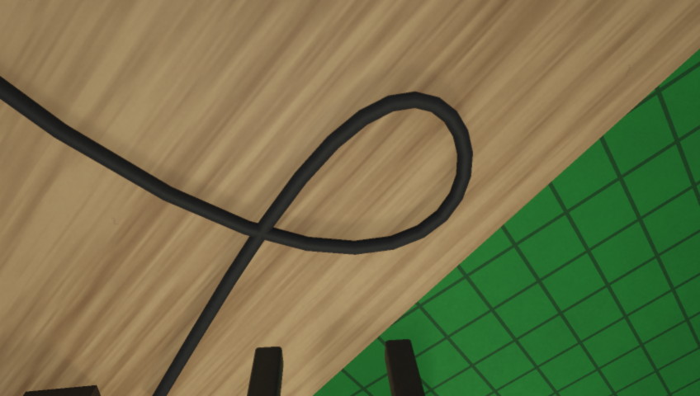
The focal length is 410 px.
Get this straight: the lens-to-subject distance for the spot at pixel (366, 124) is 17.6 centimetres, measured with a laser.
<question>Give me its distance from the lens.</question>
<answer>17.6 centimetres</answer>
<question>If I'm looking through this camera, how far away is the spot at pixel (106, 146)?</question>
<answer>approximately 17.4 centimetres</answer>
